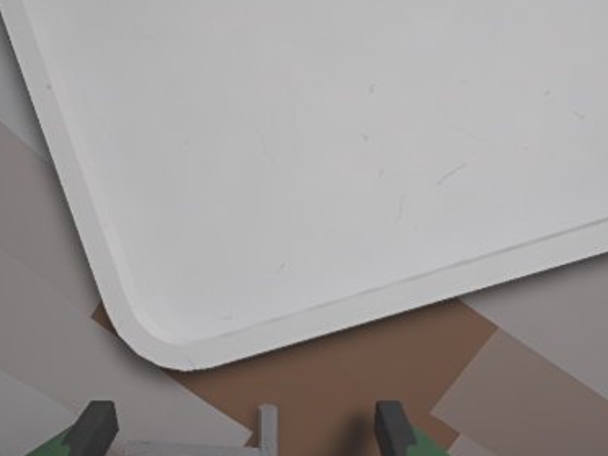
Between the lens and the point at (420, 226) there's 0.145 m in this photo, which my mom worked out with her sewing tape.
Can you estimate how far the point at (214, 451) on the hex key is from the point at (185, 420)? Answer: 0.017 m.
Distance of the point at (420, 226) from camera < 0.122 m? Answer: No.
